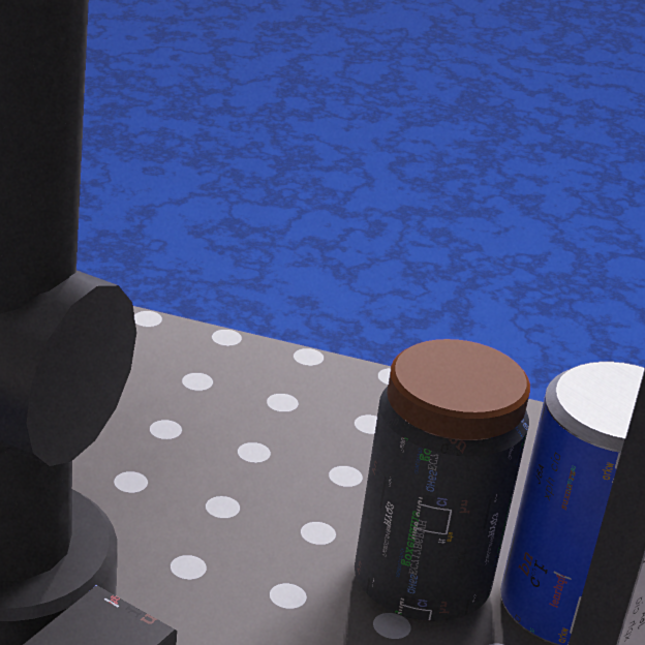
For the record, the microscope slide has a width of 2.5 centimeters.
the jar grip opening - 6 centimeters
